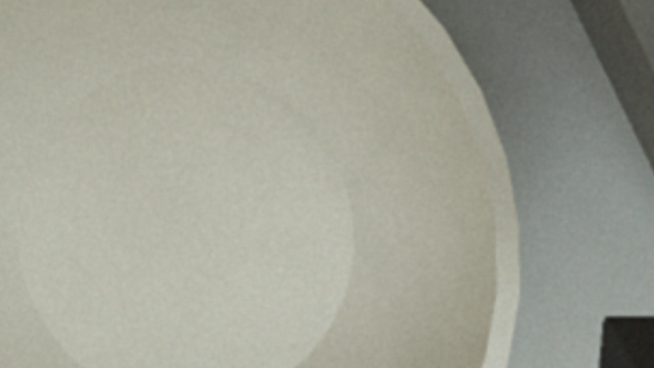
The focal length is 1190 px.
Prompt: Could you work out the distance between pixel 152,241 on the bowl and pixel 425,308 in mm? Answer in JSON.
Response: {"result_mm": 47}

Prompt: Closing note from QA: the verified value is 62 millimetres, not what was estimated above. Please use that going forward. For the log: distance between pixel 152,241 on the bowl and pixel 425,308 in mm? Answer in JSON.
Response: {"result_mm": 62}

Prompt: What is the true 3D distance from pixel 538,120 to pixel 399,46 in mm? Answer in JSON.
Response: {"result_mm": 44}

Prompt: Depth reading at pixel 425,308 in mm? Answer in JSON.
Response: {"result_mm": 234}

